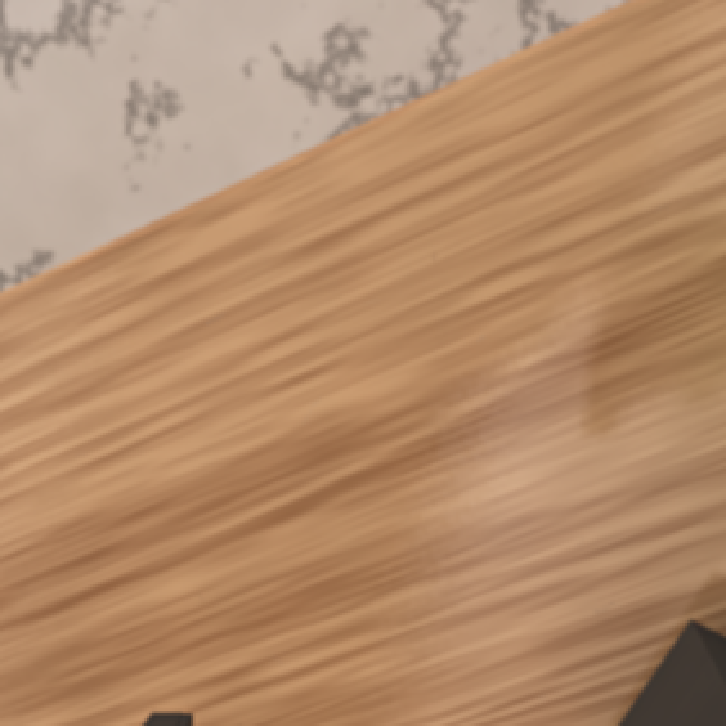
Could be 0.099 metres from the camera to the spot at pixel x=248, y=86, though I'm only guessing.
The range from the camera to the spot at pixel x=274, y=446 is 0.253 metres.
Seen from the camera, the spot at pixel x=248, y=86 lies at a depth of 0.949 metres.
